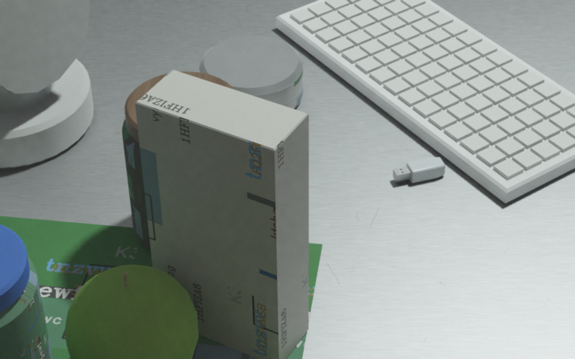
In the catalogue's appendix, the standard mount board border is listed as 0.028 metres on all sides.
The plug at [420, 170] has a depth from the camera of 0.952 metres.
